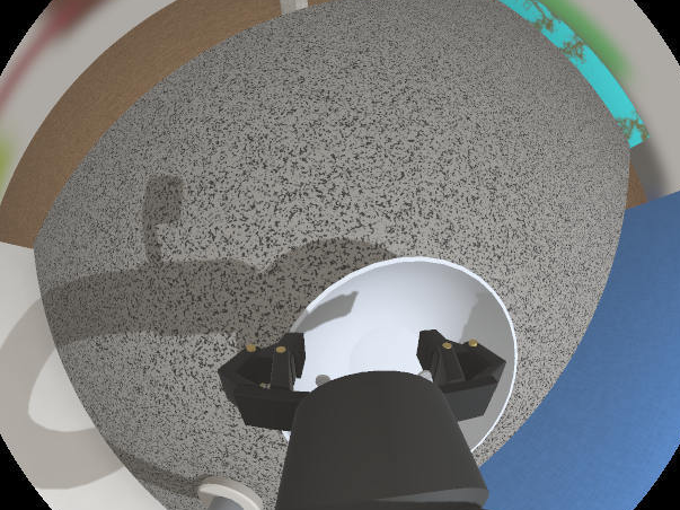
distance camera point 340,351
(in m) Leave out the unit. 0.21
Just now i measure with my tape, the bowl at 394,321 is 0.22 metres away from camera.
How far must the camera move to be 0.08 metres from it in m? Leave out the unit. 0.14
